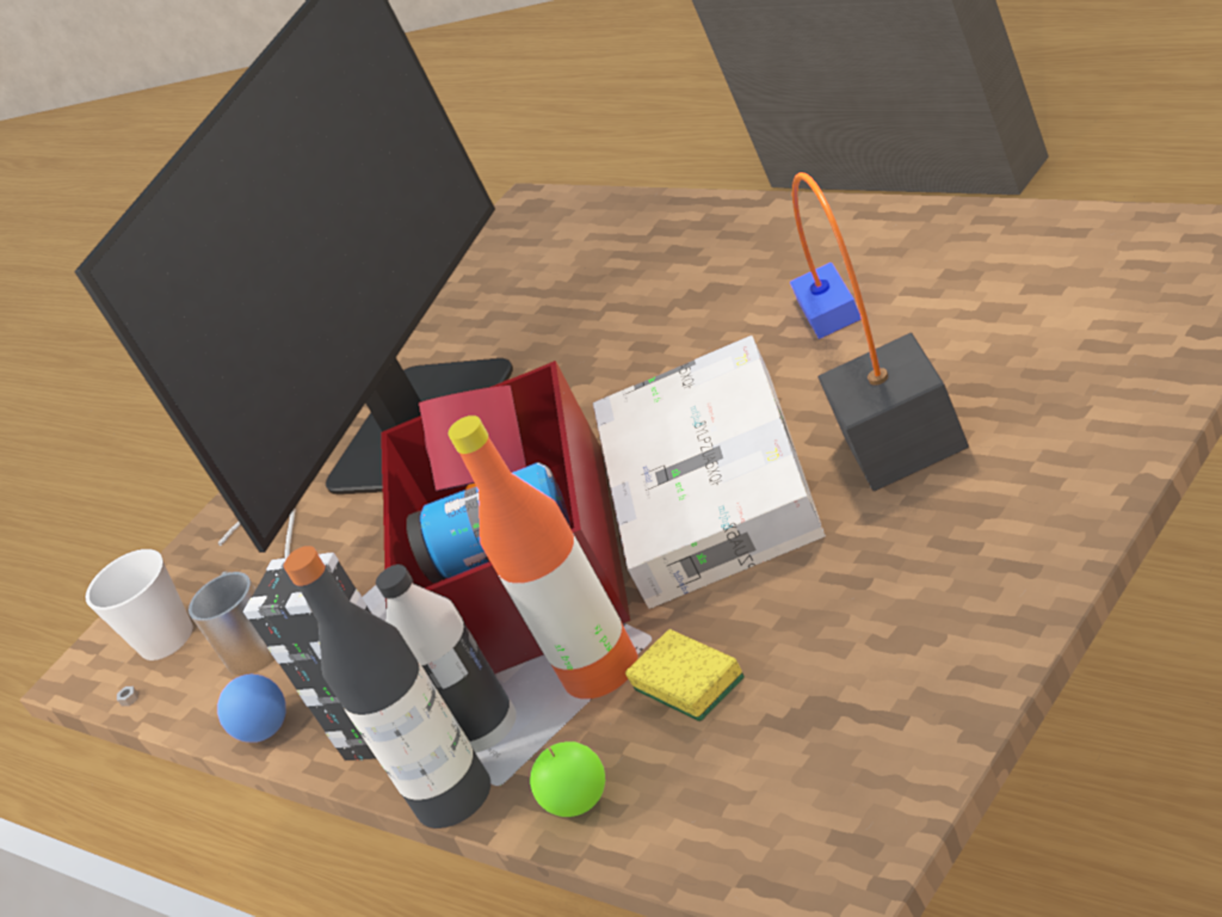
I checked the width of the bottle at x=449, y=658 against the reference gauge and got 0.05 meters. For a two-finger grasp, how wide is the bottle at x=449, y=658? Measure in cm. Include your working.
Real span ~ 5.0 cm (your figure)
No estimate is needed, so the answer is 5.0 cm.
